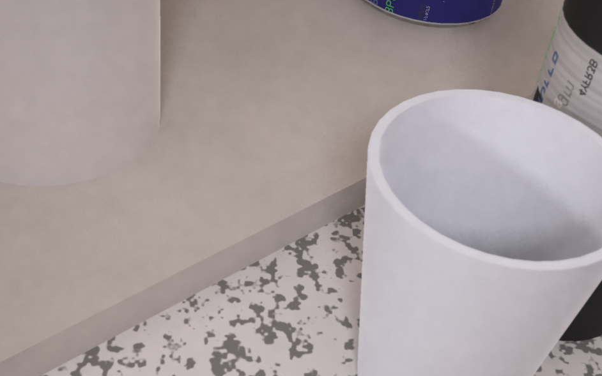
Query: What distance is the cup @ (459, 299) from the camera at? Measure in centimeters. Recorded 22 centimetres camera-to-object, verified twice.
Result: 22 centimetres
